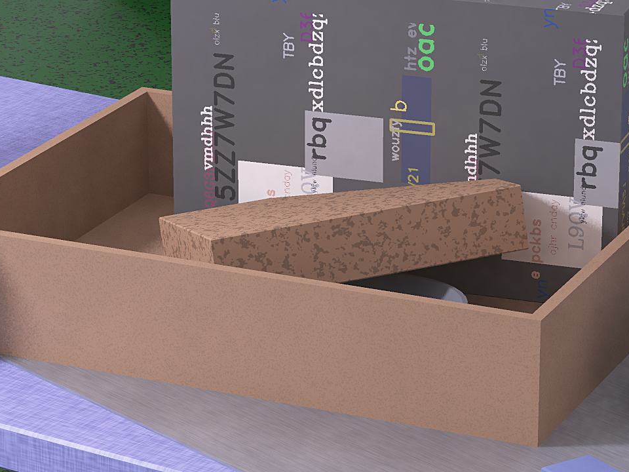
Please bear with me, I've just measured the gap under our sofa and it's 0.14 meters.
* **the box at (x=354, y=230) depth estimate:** 1.9 meters
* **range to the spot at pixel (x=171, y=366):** 1.9 meters
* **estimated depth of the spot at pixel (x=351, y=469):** 1.8 meters
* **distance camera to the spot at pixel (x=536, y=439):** 1.8 meters
